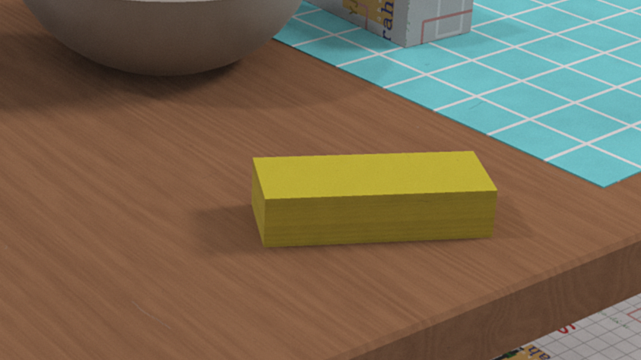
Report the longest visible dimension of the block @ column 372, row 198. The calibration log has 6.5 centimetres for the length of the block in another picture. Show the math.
Distance ~ 51.8 cm
Edge pixels: (251, 202), (496, 195)
Size in the image = sqrt((496 - 251)**2 + (202 - 195)**2) = 245 px
Focal length ~ 1410 px
Actual size = distance * size in the image / focal length = 51.8 * 245 / 1410 = 9.0 cm
